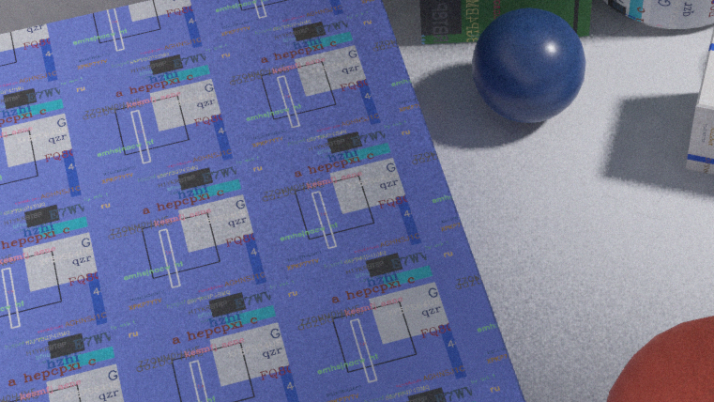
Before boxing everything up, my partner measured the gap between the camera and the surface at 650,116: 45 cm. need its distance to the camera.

The stated value is 45 cm.

